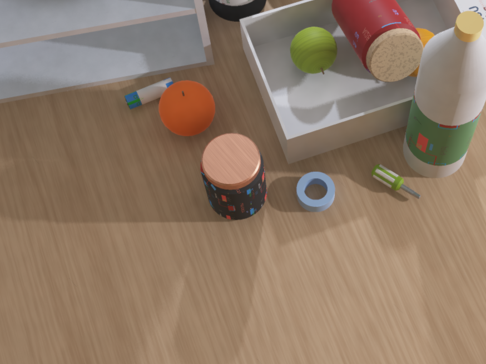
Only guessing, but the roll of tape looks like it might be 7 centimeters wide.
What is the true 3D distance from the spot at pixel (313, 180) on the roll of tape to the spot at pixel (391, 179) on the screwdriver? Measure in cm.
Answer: Roughly 10.6 centimeters.
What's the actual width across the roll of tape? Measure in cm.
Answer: Roughly 5 centimeters.
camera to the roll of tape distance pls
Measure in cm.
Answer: Roughly 121.3 centimeters.
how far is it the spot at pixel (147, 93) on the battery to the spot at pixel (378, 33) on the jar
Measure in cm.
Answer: Roughly 34.1 centimeters.
